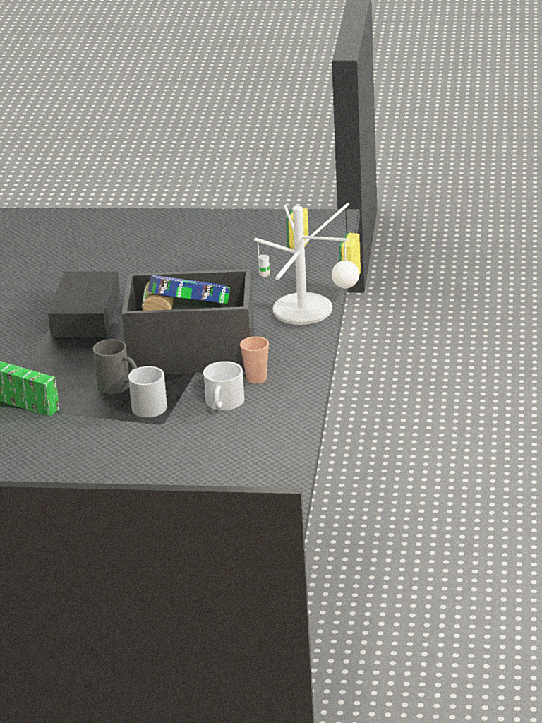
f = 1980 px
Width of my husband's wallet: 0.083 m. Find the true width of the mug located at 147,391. approx. 0.08 m
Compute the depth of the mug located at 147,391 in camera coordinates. approx. 4.56 m
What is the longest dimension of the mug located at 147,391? approx. 0.12 m
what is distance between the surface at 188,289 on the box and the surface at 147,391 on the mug approx. 0.31 m
